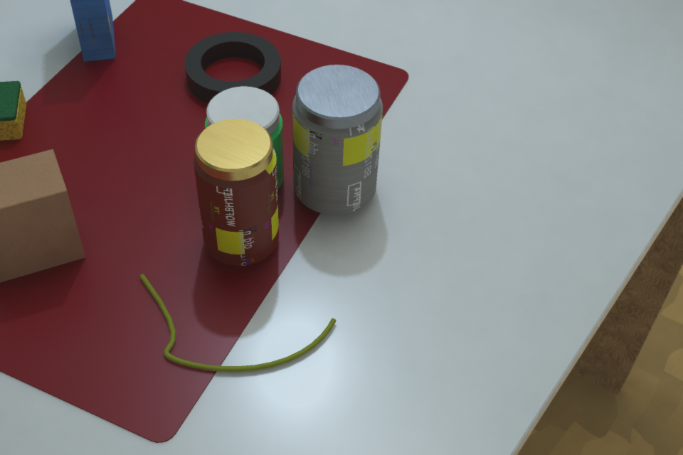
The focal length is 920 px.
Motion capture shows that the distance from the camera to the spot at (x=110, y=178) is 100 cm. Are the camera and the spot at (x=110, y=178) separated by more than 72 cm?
Yes.

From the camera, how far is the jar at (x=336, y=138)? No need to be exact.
Depth: 88 cm.

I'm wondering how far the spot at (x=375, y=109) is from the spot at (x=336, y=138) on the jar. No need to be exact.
5 cm

